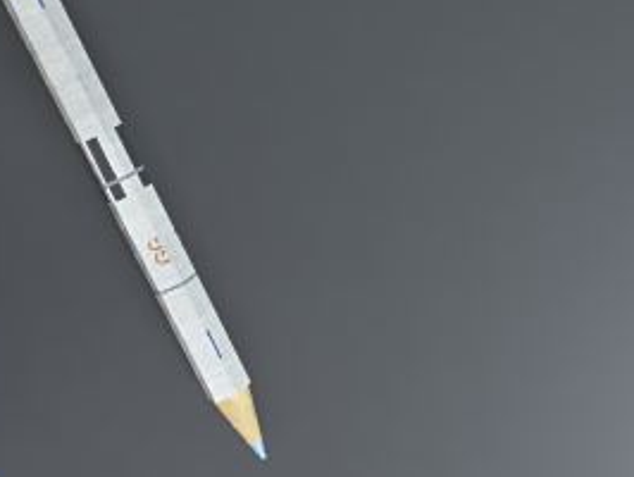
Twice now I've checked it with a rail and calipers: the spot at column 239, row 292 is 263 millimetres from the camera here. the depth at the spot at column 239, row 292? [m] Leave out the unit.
0.263

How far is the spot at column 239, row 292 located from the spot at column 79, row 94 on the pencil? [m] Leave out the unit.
0.059

